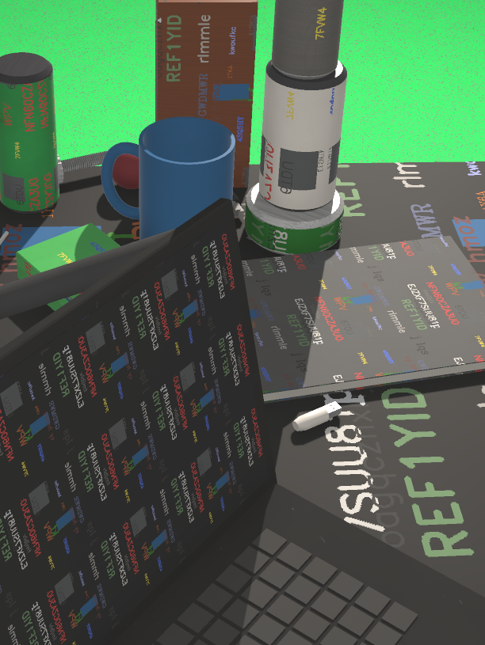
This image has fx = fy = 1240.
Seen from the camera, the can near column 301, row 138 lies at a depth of 999 millimetres.
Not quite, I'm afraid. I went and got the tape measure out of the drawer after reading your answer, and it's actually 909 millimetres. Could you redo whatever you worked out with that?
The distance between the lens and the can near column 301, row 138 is 909 millimetres.
